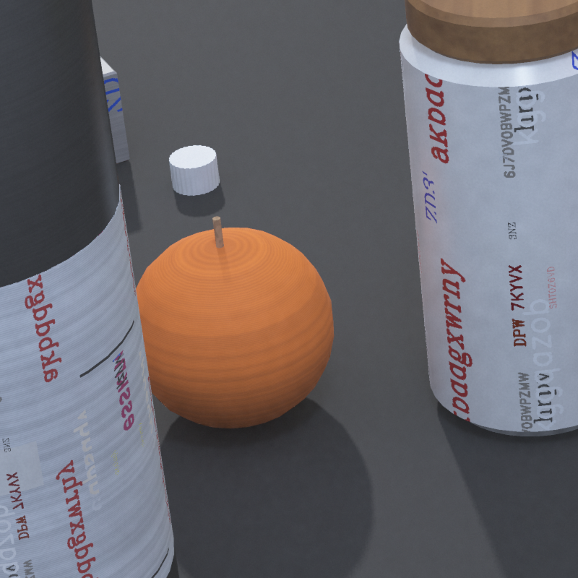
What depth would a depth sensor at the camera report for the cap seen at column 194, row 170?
1034 mm
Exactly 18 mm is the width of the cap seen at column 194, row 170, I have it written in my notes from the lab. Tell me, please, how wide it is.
18 mm
